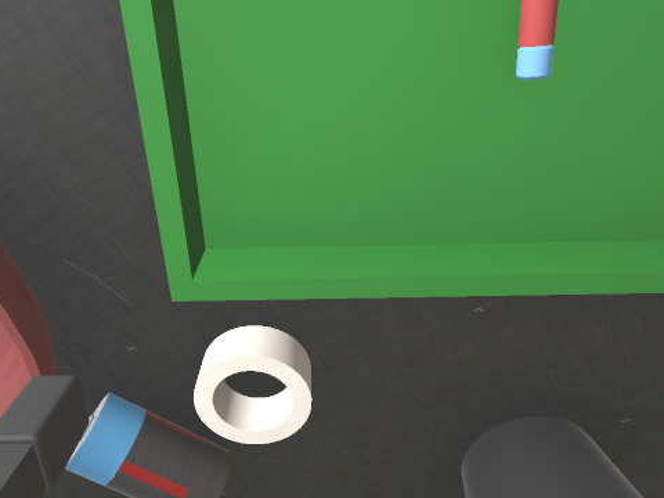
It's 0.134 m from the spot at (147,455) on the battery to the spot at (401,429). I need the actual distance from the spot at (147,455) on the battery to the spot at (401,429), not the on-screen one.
0.134 m
